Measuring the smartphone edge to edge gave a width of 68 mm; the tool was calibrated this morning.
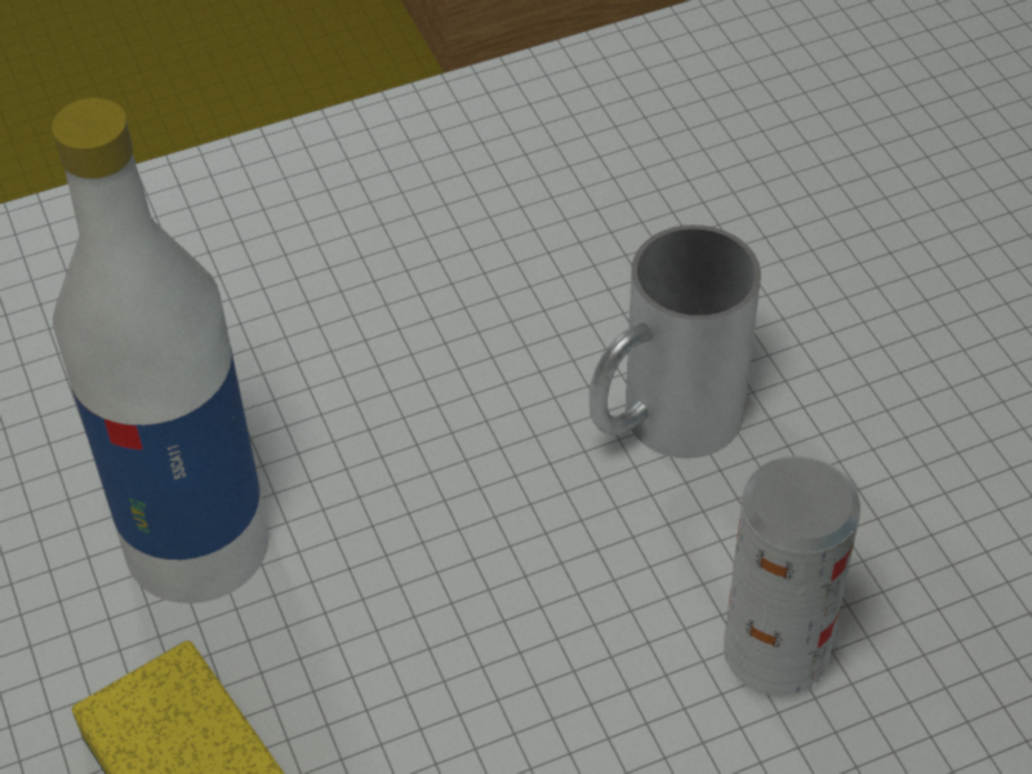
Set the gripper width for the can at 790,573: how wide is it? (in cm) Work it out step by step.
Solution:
Depth ≈ 88.3 cm
Edges: (734, 564), (844, 586)
Apparent size = √((844 − 734)² + (586 − 564)²) = 112 px
Focal length ≈ 1910 px
Real size = depth × apparent size / focal length = 88.3 × 112 / 1910 = 5.2 cm
